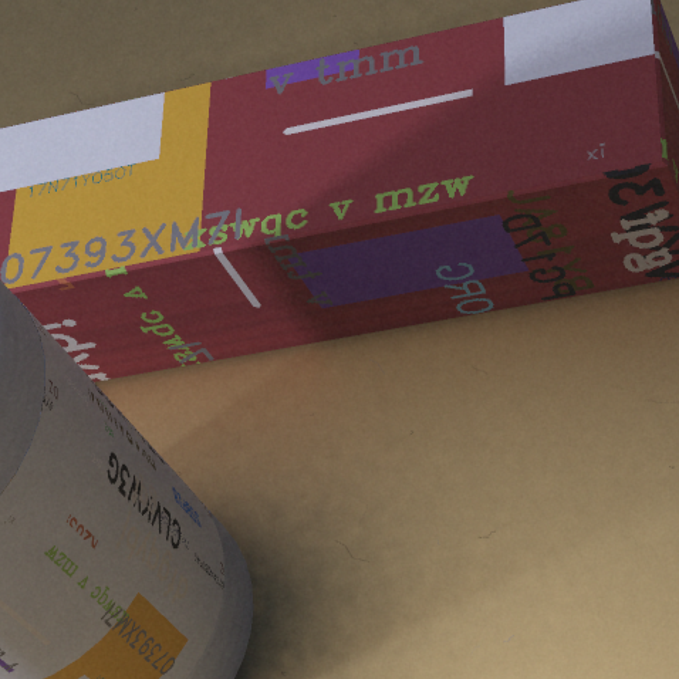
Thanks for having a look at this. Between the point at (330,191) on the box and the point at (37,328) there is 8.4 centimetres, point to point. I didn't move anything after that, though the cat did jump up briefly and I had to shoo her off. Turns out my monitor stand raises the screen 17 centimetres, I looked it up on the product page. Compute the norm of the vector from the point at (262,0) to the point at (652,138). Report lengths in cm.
14.5 centimetres.
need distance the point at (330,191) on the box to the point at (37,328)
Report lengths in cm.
8.4 centimetres.
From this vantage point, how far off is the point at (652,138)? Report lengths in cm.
40.8 centimetres.
